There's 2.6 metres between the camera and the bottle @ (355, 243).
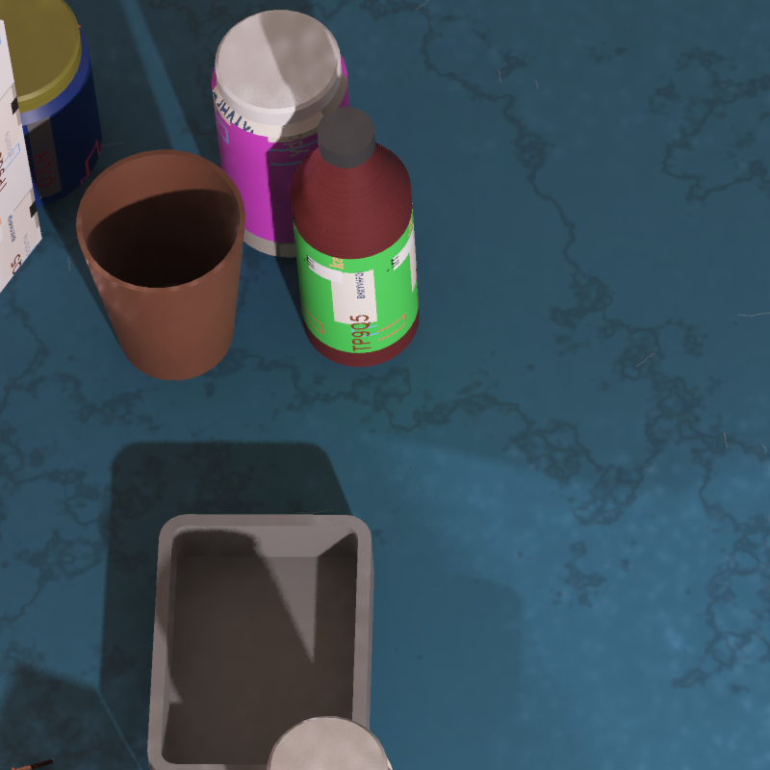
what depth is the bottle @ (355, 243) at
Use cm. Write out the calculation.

Distance ~ 260.0 cm, as given
Answer: 260.0 cm
